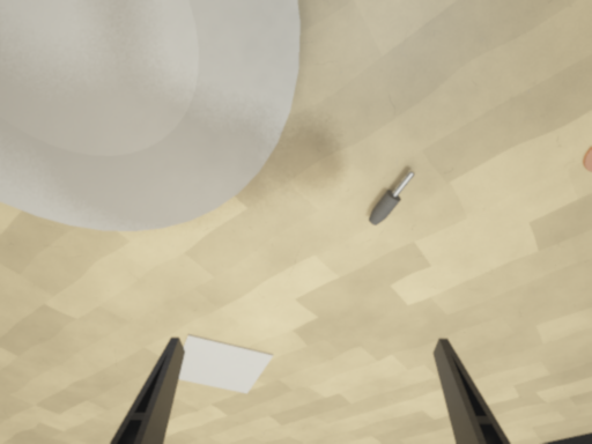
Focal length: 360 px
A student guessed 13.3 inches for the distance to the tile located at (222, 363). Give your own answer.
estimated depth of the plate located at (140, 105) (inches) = 7.1
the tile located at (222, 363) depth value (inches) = 13.2
